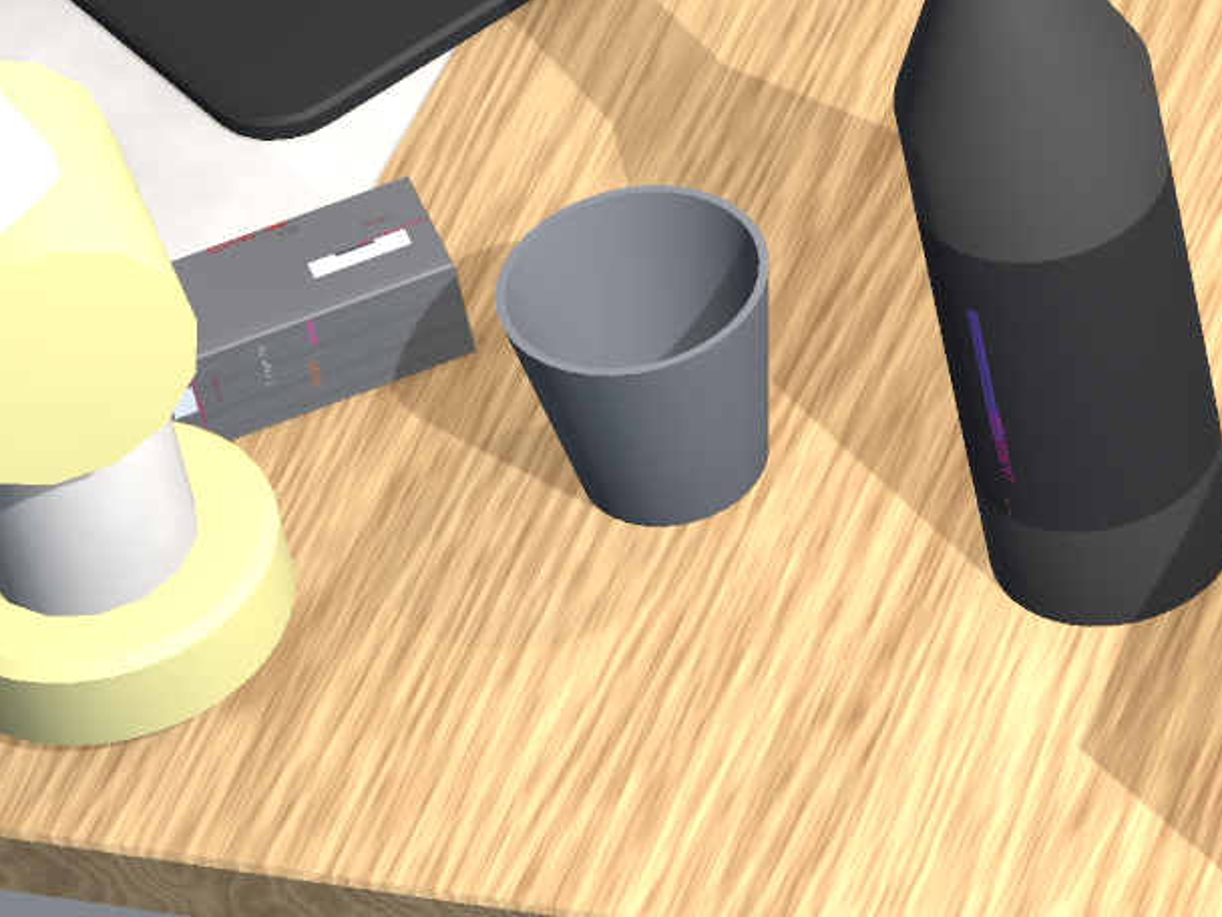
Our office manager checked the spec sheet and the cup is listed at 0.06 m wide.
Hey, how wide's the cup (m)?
0.06 m
